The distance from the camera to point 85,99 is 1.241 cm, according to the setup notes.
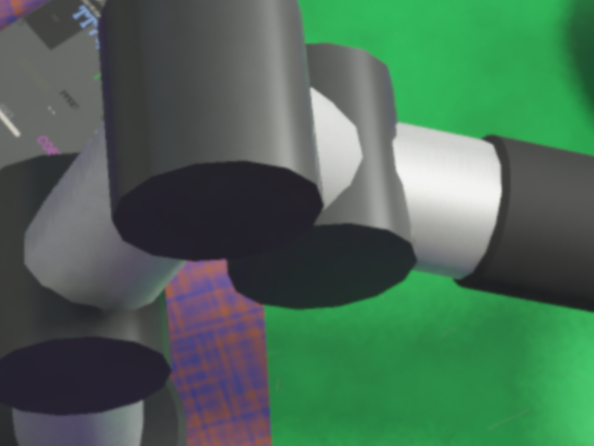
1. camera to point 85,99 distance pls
I think there's been a mix-up: it looks like 1.241 meters, not 1.241 cm.
